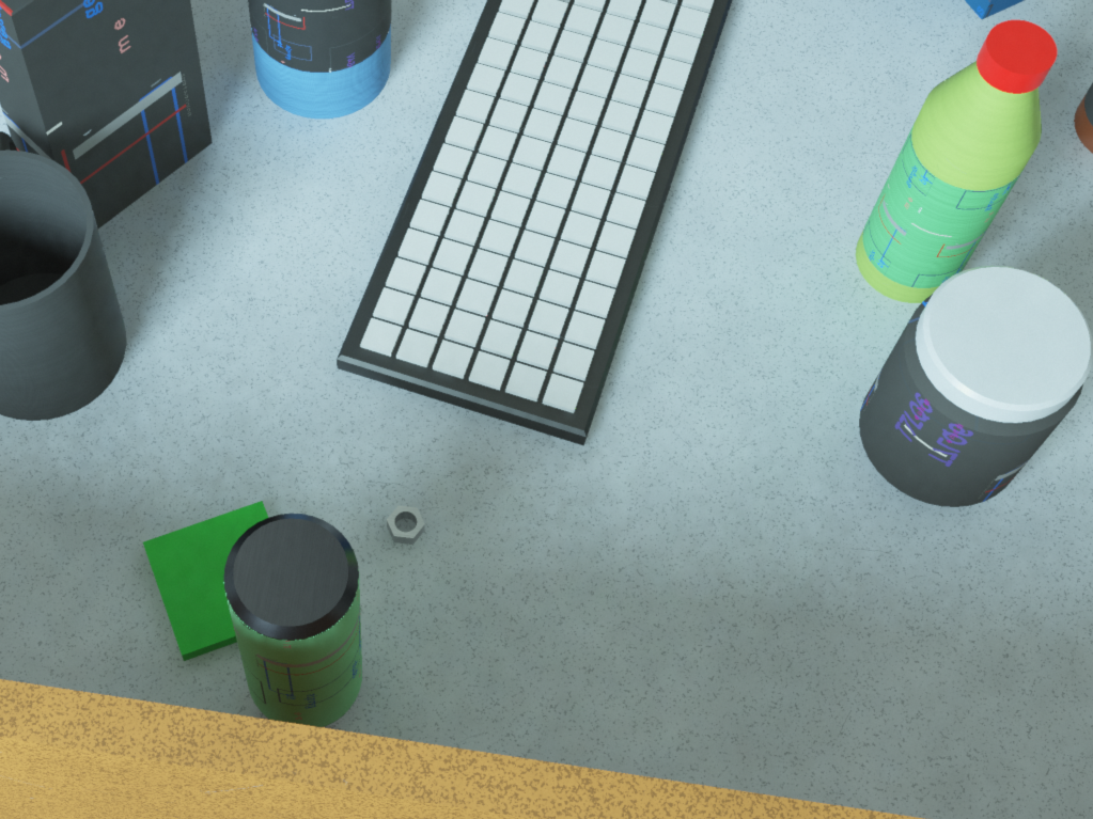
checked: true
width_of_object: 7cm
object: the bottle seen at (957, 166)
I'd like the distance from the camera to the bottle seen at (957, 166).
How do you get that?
Physical span = 7.0 cm (from the question)
Edge pixels: (910, 130), (1010, 189)
Span in the image = √((1010 - 910)² + (189 - 130)²) = 116 px
Focal length ≈ 1630 px
Depth = focal length × physical span / span in the image = 1630 × 7.0 / 116 = 98.4 cm
